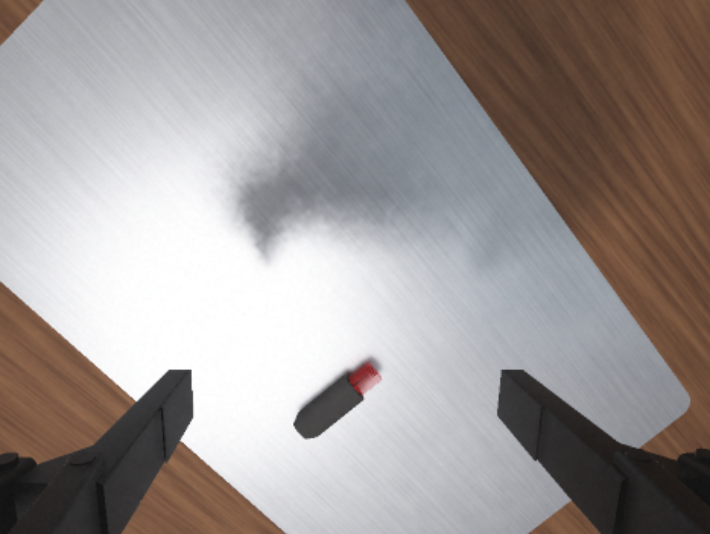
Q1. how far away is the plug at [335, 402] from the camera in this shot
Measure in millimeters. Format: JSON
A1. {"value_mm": 250}

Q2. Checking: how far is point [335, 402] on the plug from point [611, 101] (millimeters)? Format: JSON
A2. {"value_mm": 217}

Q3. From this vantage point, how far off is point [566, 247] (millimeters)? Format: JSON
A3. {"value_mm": 267}

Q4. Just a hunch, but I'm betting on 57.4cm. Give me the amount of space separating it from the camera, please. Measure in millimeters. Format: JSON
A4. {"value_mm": 267}

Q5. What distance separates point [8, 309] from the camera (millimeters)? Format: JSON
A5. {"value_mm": 235}

